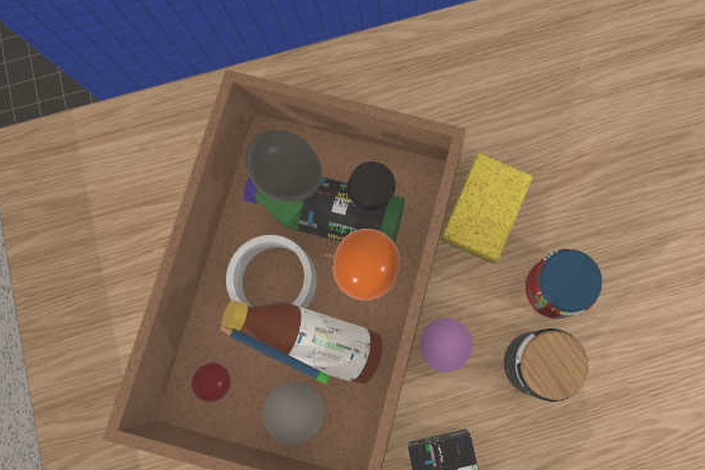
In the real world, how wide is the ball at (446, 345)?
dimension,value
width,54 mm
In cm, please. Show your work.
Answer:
Physical size ≈ 5.4 cm (as stated)
No estimate is needed, so the answer is 5.4 cm.
